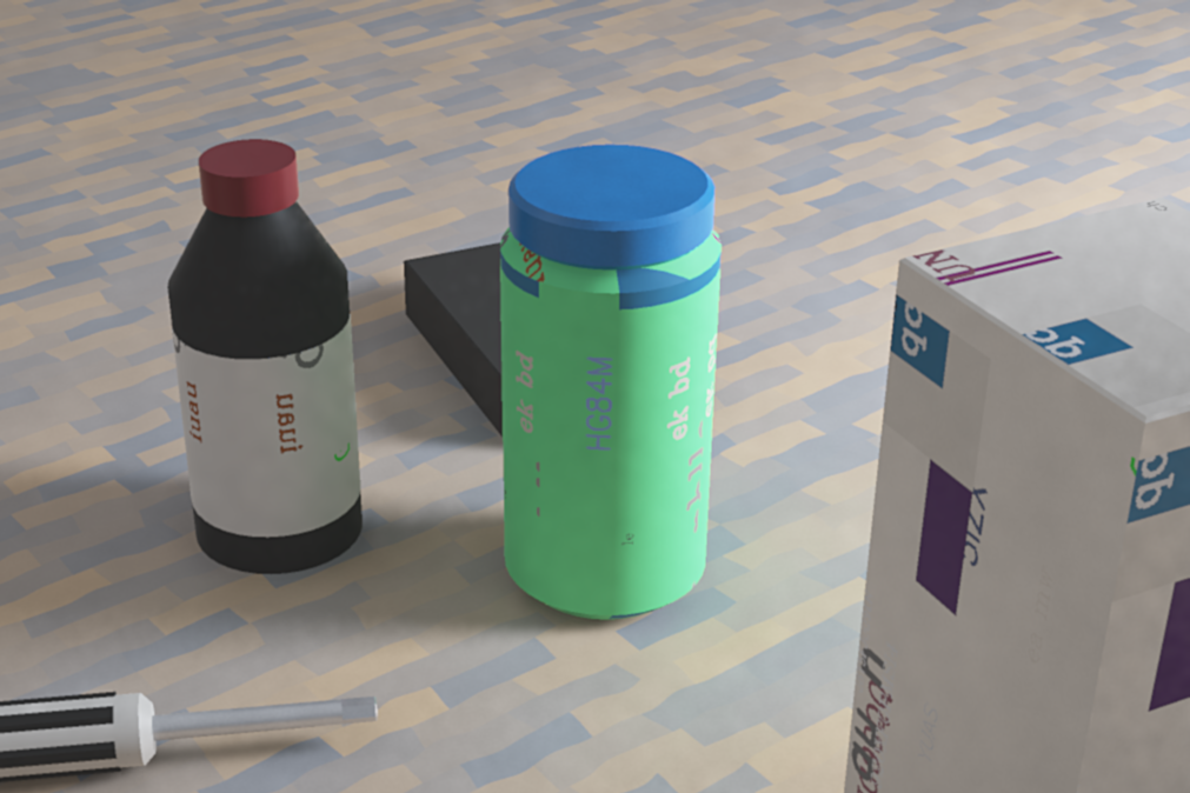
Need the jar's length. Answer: 145 mm
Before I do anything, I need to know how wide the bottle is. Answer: 56 mm
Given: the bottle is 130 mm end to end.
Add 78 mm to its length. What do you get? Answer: 208 mm
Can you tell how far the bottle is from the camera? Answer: 536 mm
